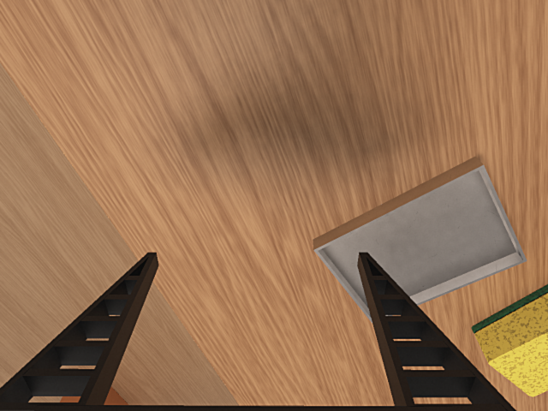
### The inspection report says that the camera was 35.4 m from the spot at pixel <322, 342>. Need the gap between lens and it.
That 35.4 m doesn't fit this picture. I'd estimate 35.4 cm.

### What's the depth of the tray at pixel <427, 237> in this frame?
28.4 cm.

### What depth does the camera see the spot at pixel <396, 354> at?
13.4 cm.

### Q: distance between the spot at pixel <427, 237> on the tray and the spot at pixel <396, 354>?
16.8 cm.

